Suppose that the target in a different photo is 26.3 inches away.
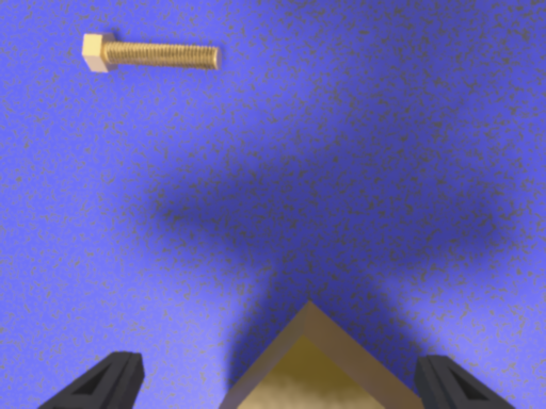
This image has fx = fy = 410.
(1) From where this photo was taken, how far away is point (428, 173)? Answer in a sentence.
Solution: I'd estimate 5.4 inches.
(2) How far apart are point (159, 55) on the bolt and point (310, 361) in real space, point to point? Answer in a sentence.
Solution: I get 4.3 inches.
